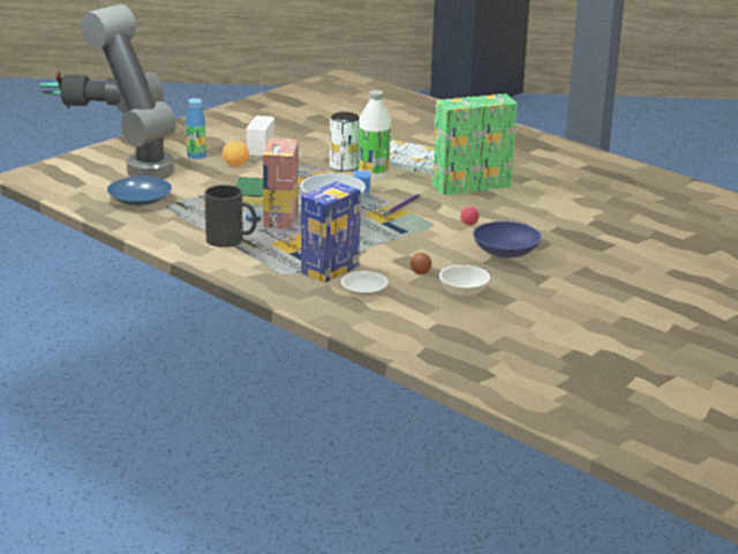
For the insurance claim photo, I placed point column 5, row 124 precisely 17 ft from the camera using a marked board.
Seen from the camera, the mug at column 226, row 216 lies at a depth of 9.3 ft.
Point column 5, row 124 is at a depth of 17 ft.
